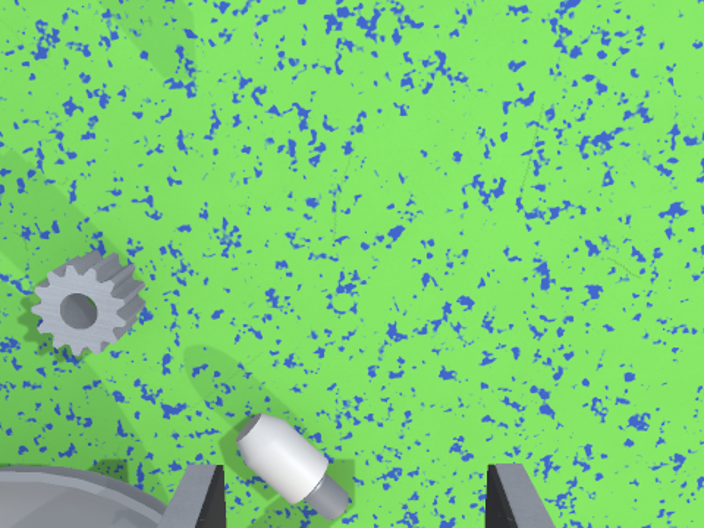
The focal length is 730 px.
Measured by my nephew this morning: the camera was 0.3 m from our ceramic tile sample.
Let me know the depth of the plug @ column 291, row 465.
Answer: 0.22 m.
